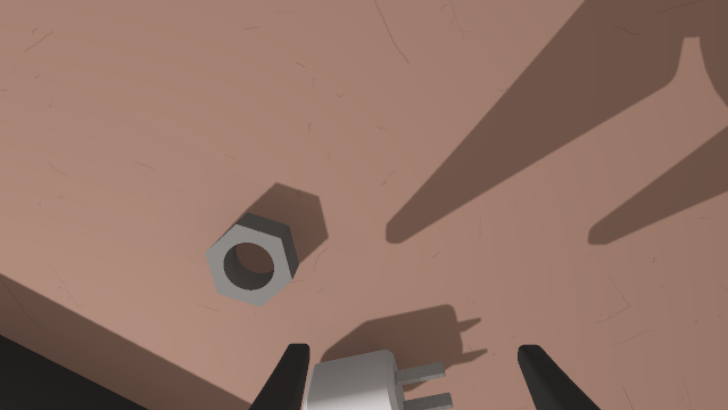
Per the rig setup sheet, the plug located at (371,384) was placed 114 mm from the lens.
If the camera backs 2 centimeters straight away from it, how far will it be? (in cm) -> Going by the figure you gave, it's 13.4 centimeters.
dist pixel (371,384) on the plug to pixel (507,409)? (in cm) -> I get 4.8 centimeters.
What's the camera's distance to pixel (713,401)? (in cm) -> The depth is 13.1 centimeters.
